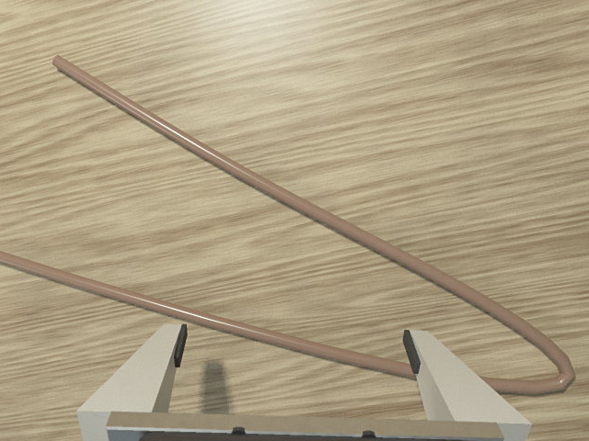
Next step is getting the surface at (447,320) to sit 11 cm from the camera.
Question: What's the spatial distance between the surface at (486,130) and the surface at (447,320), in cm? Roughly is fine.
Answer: Around 8 cm, point to point.

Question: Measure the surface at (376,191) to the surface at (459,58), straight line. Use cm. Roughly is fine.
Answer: I'd say 6 cm.

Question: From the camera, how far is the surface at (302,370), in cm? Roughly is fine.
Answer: It's 22 cm away.

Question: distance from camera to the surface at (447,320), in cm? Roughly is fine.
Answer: About 21 cm.

